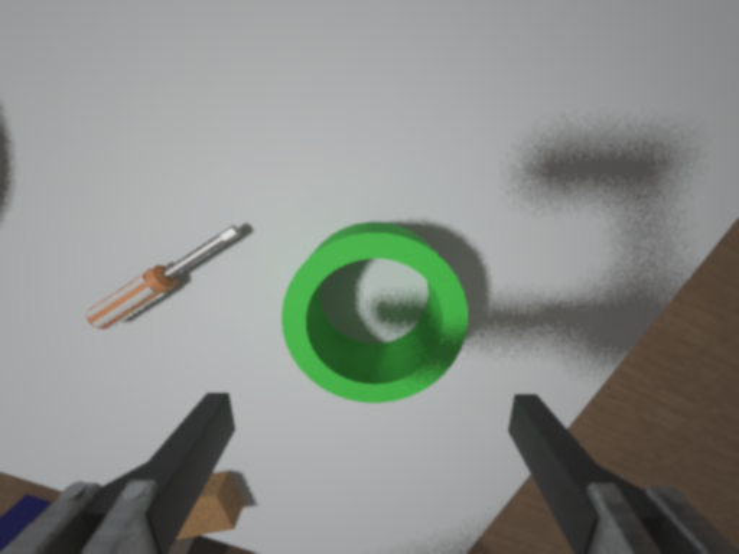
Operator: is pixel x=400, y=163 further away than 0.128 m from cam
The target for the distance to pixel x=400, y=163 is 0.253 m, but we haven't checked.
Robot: yes
